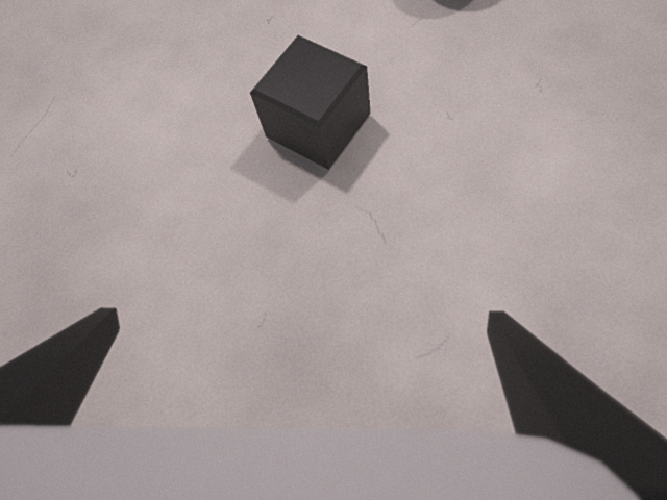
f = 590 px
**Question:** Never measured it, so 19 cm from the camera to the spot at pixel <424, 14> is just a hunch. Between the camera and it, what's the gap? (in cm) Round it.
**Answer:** 23

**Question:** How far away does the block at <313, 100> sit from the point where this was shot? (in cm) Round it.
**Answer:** 18

